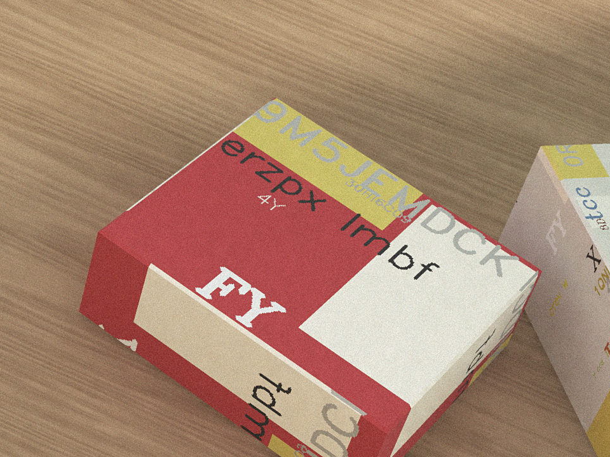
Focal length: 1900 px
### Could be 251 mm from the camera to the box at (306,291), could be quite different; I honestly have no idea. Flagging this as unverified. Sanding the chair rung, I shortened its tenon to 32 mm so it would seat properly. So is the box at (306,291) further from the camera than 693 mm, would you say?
No.

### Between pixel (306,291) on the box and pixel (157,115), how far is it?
Estimated: 99 mm.

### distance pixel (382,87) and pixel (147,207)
It comes to 126 mm.

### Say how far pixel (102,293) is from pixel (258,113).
~67 mm

